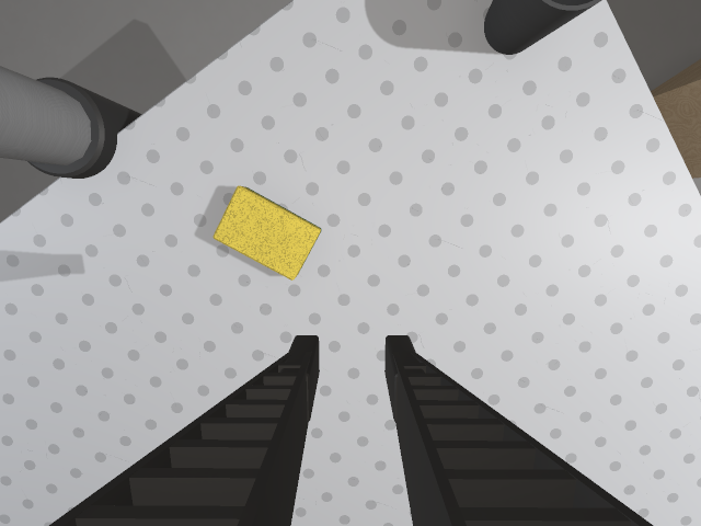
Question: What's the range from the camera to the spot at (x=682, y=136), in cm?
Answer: 107.2 cm

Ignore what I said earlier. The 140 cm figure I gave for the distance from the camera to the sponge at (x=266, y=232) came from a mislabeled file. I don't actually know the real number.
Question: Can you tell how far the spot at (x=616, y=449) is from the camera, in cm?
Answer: 38.3 cm

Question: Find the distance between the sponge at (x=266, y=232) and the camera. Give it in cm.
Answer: 31.8 cm

